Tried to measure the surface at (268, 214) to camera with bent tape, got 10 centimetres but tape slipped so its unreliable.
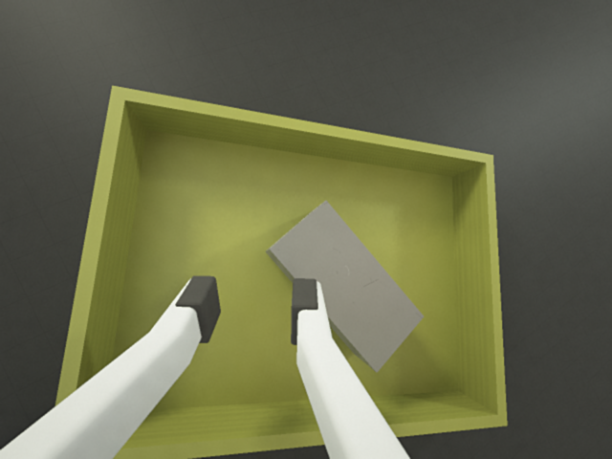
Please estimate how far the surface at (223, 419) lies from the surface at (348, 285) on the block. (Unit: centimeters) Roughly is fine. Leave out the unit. 8
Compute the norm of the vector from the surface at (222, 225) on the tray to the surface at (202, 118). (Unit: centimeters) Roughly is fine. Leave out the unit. 5
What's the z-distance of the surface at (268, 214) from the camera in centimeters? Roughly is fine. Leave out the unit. 14
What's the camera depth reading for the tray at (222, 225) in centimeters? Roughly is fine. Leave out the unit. 14
